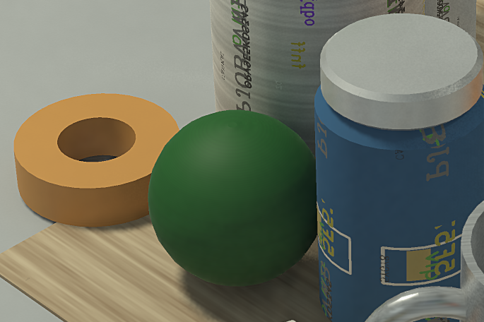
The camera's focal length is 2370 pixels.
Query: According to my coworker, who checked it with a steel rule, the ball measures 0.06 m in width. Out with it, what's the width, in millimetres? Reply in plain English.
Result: The ball has a width of 60 mm.
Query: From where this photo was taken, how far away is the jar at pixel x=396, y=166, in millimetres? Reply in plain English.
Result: The depth at the jar at pixel x=396, y=166 is 784 mm.
